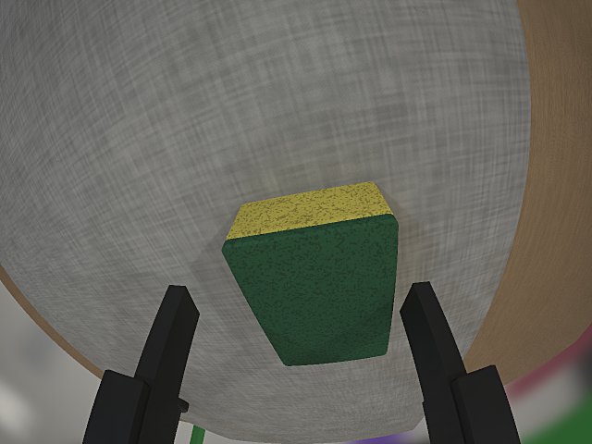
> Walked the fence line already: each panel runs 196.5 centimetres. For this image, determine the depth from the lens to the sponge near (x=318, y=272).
Somewhere near 10.1 centimetres.
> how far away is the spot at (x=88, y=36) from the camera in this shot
I'd say 7.4 centimetres.
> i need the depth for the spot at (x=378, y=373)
Approximately 24.2 centimetres.
